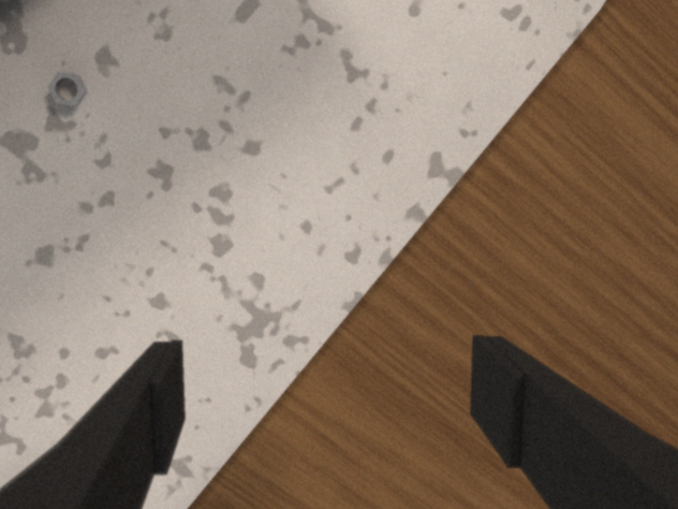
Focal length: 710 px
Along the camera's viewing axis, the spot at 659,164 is 24.8 cm out.
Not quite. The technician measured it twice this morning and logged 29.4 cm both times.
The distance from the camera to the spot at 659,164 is 29.4 cm.
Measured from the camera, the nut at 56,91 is 25.2 cm away.
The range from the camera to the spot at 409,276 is 29 cm.
